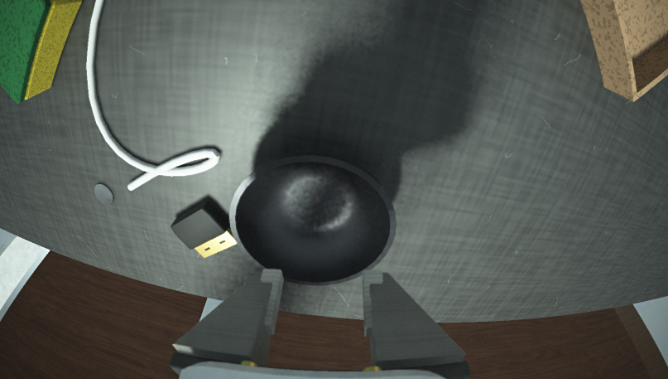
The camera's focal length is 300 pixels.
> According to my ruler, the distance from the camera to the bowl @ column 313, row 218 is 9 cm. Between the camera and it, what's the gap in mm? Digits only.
90
